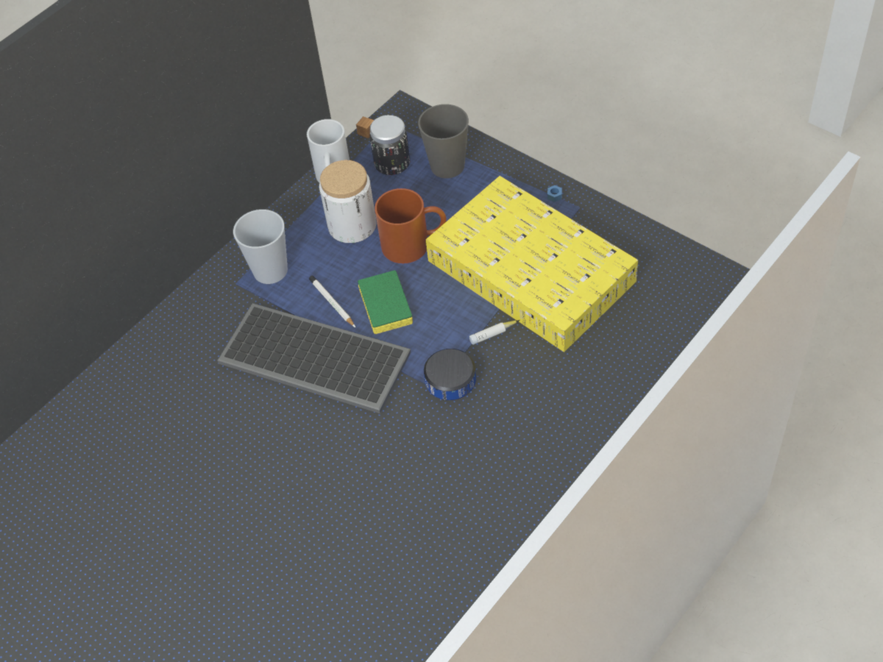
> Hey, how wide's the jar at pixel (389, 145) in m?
My estimate is 0.07 m.
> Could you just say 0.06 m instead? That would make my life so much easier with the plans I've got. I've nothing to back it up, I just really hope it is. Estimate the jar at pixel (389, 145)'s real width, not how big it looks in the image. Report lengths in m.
Approximately 0.07 m.
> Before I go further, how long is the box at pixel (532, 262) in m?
I'd put the box at pixel (532, 262) at 0.32 m.
